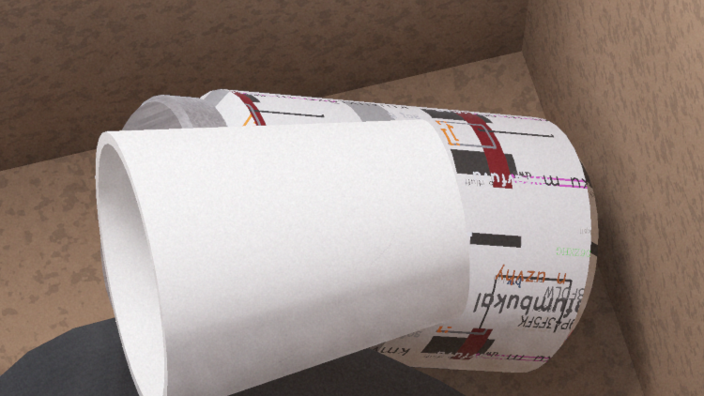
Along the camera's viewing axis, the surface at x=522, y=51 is 115 cm out.
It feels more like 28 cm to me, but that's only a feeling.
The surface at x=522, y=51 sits 115 cm from the camera.
